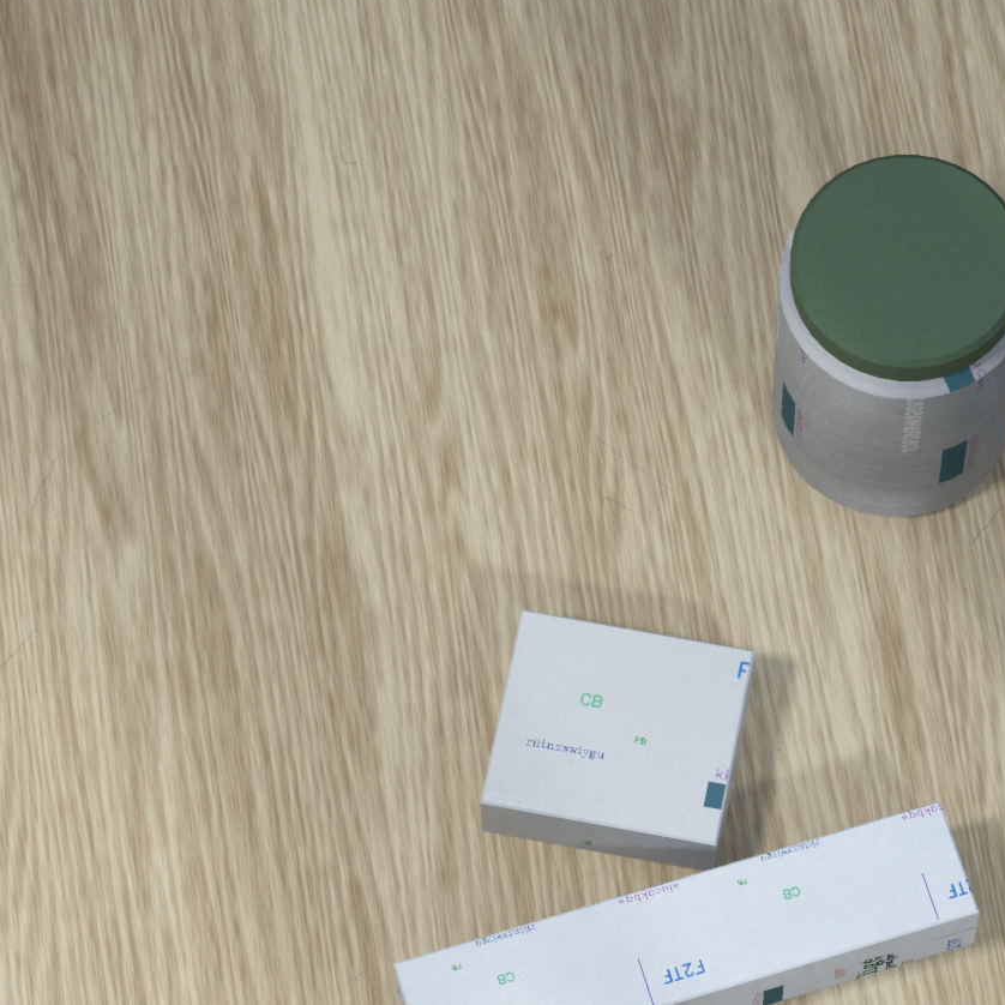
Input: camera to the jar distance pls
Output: 1.86 meters
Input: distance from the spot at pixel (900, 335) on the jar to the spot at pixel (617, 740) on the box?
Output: 0.17 meters
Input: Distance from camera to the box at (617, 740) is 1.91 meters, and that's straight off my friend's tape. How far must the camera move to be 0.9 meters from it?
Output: 1.01 meters
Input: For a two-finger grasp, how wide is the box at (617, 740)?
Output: 0.08 meters
